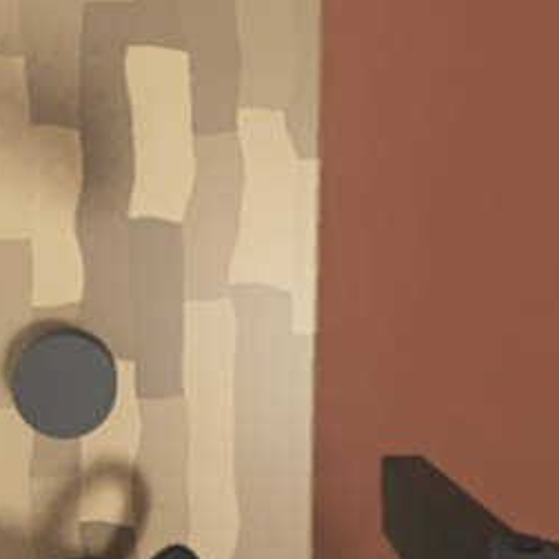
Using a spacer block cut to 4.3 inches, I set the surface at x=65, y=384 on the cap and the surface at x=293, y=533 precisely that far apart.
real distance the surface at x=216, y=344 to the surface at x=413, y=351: 15 inches
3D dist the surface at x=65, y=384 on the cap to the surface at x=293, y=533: 4.3 inches
